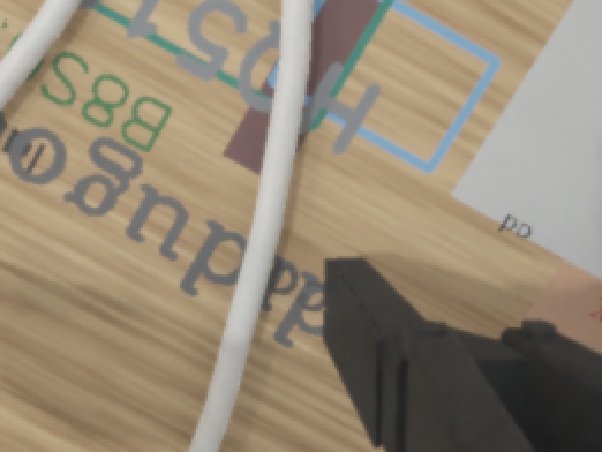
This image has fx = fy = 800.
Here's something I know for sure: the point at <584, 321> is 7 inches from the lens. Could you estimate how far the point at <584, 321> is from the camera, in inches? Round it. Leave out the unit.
7

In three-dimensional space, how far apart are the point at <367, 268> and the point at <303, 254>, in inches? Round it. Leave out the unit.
1

